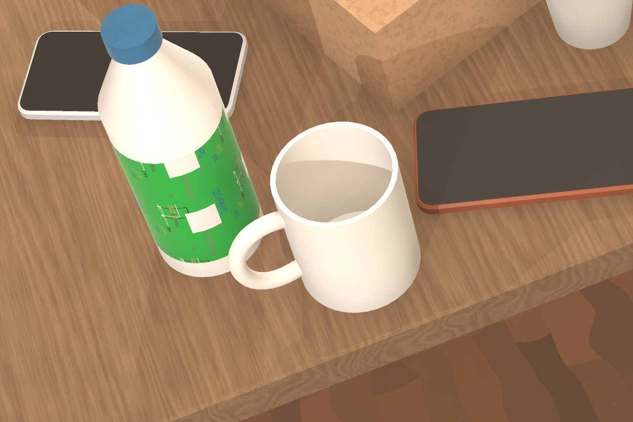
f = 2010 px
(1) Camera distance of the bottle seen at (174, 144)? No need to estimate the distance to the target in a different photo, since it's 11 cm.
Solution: The camera is 107.3 cm from the bottle seen at (174, 144).
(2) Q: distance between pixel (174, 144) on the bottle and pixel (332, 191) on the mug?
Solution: 12.2 cm
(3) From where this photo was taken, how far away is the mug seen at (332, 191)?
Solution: Approximately 115.7 cm.
